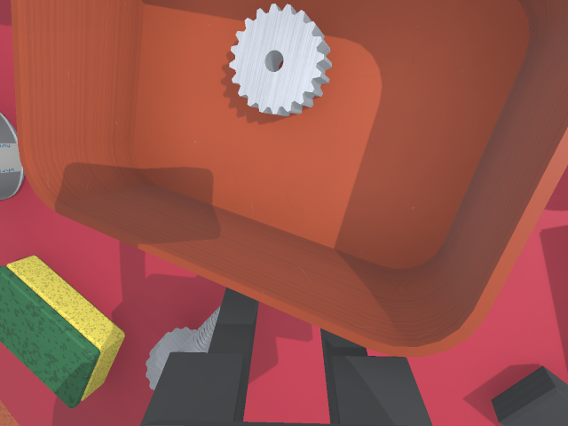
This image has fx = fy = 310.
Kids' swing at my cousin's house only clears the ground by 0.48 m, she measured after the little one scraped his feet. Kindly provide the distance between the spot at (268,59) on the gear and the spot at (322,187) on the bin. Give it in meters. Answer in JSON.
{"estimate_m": 0.058}

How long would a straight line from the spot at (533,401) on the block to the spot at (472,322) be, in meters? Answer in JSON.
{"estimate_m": 0.081}

